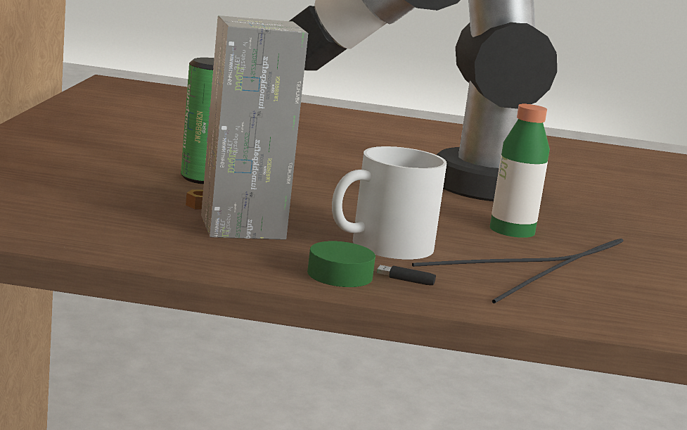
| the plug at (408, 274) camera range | 103 centimetres. |
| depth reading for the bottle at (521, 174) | 118.4 centimetres. |
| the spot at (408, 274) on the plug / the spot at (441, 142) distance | 59.3 centimetres. |
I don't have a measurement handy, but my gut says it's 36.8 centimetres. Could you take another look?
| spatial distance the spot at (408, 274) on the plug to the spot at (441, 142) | 59.3 centimetres. |
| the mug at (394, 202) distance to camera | 107.5 centimetres. |
